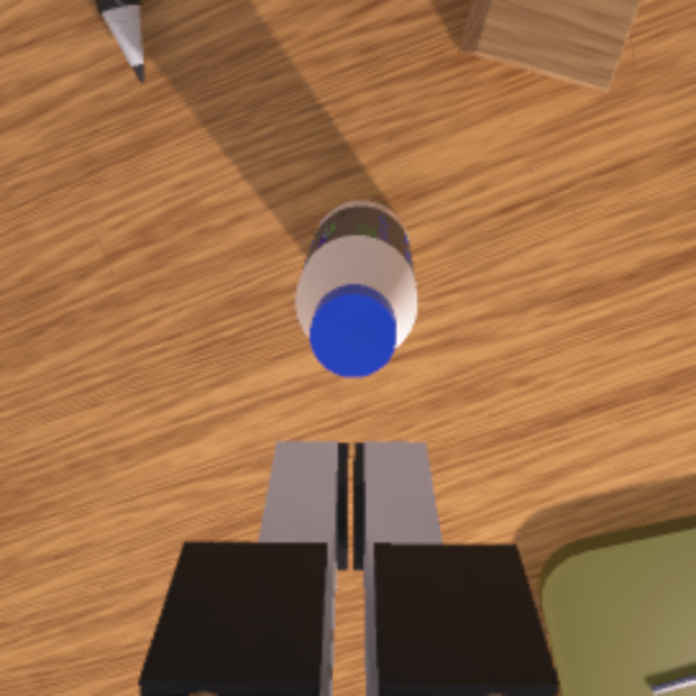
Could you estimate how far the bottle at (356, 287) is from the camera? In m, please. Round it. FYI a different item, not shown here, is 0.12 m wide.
about 0.29 m
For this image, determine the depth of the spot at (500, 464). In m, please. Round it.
about 0.45 m
